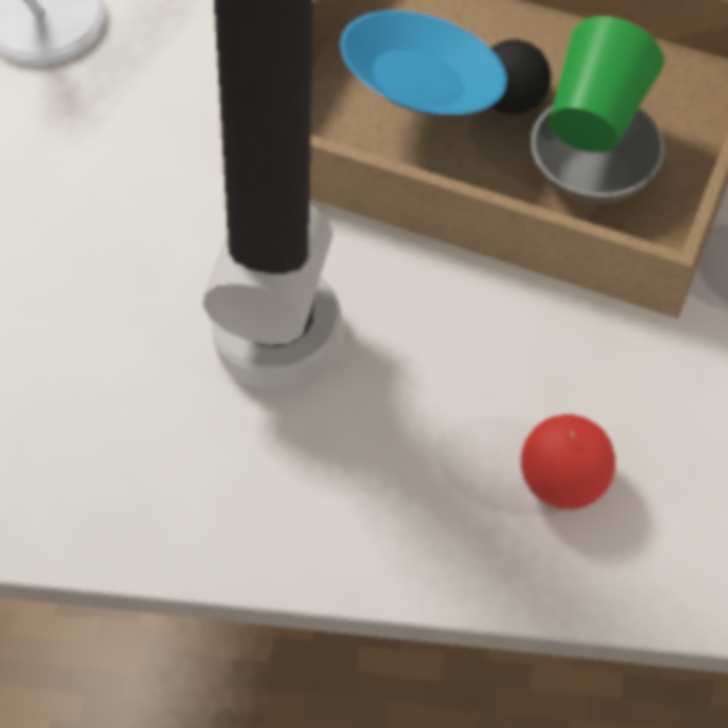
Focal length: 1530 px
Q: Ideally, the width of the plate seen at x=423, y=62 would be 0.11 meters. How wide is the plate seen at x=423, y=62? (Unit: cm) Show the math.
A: Depth ≈ 129.8 cm
Opposite edges: (342, 36), (502, 90)
Apparent size = √((502 − 342)² + (90 − 36)²) = 169 px
True size = depth × apparent size ÷ focal length = 129.8 × 169 ÷ 1530 = 14.3 cm
